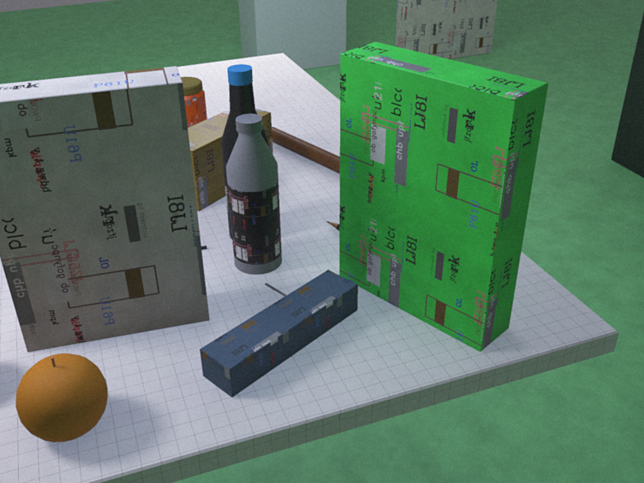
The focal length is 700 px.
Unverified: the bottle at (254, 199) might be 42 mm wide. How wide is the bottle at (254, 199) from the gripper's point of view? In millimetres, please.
58 mm
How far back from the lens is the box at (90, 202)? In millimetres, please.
682 mm
